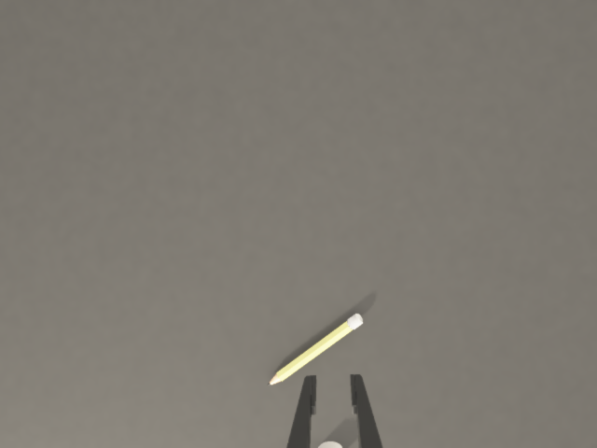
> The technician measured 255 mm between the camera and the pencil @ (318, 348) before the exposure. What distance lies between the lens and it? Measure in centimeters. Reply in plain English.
I'll go with the given 25.5 cm.
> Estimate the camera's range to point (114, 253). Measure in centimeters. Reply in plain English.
The depth is 24.6 cm.
